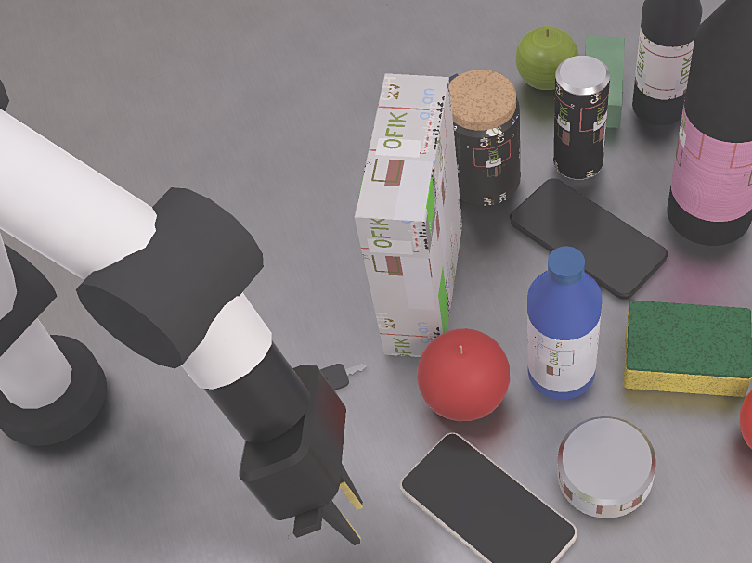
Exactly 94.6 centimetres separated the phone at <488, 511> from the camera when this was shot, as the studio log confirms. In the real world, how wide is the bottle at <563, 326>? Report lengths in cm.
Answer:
6
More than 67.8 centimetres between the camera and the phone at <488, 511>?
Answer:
Yes.
